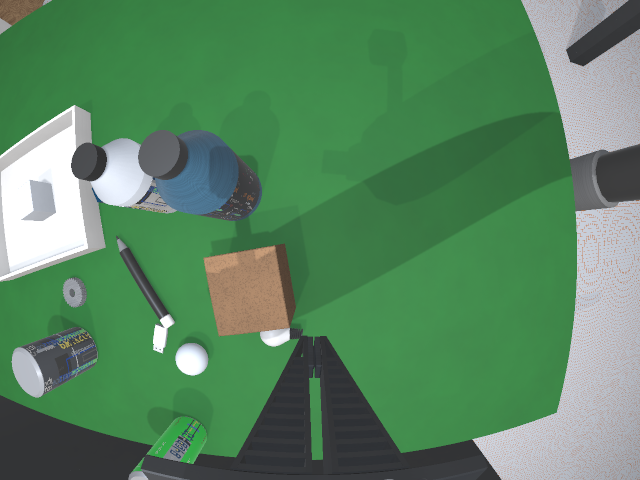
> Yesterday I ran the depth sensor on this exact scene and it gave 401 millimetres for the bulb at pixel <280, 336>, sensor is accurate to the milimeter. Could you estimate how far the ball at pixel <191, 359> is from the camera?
389 millimetres
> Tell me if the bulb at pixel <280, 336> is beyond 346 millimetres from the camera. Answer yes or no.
Yes
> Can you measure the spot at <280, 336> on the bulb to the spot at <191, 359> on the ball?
131 millimetres
